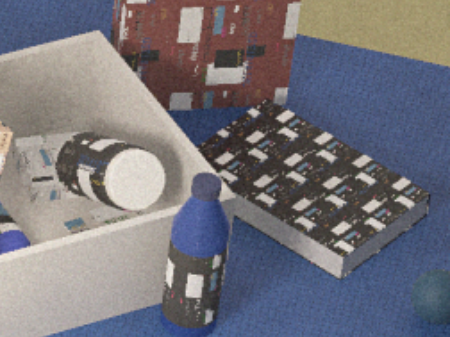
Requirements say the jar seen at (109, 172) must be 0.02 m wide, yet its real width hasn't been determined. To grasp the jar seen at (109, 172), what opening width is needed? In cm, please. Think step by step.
Depth ≈ 380.4 cm
Endpoints: (100, 201), (120, 142)
Span in pixels = sqrt((120 - 100)^2 + (201 - 142)^2) = 62 px
Focal length ≈ 3700 px
Actual span = depth * span in pixels / focal length = 380.4 * 62 / 3700 = 6.4 cm
